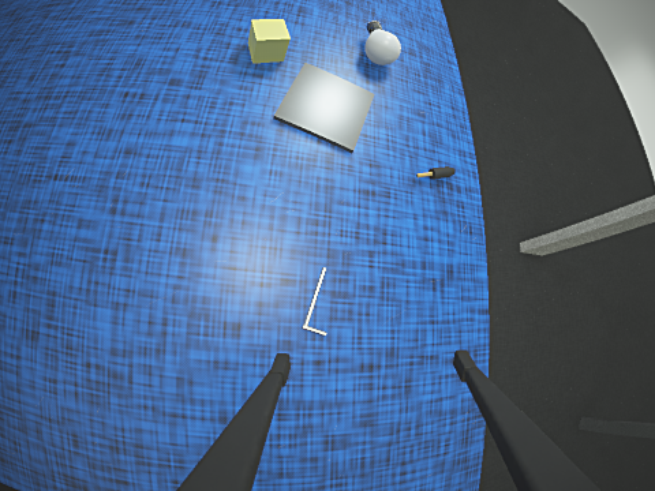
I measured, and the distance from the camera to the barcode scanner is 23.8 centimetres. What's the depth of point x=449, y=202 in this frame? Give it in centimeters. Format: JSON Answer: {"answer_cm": 30.1}
